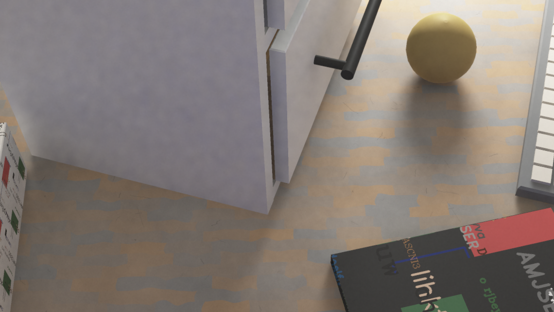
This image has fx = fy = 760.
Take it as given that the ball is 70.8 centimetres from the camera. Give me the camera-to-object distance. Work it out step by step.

Depth ≈ 70.8 cm (your figure)
No estimate is needed, so the answer is 70.8 cm.
